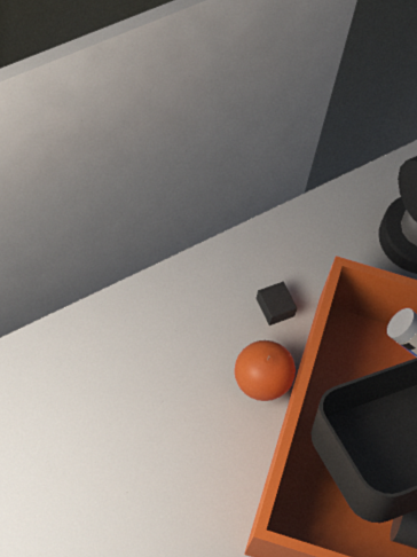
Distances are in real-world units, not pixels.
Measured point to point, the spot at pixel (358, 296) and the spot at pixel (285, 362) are 157 millimeters apart.
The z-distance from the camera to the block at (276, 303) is 1201 millimeters.
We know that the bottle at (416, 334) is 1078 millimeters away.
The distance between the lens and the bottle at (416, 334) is 1078 millimeters.
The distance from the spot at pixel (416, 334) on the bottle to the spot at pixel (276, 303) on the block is 215 millimeters.
